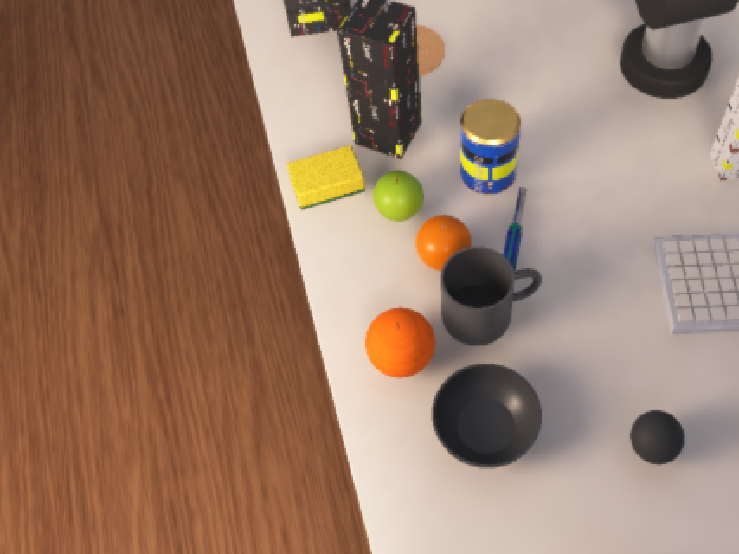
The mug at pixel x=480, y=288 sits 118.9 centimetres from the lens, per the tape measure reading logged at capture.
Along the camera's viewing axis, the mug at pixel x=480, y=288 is 118.9 centimetres out.
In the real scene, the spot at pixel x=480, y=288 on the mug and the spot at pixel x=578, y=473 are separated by 27.5 centimetres, point to point.
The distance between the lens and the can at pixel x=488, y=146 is 117.2 centimetres.
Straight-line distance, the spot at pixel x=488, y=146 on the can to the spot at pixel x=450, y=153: 14.8 centimetres.
